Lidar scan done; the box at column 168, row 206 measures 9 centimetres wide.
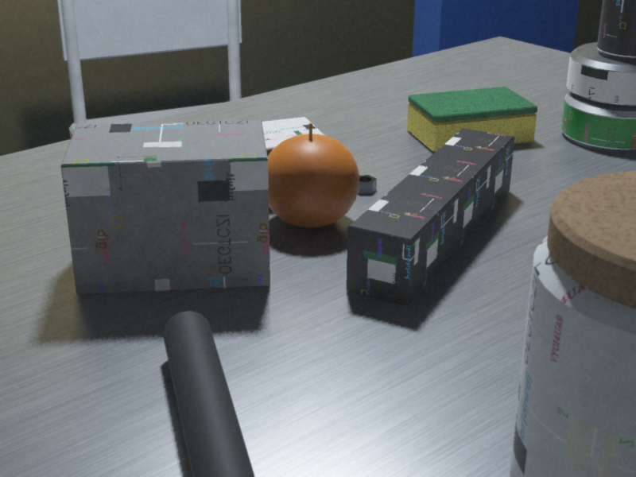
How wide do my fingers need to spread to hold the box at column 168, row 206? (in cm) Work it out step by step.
True size = 9.0 cm (given)
So the width is 9.0 cm.
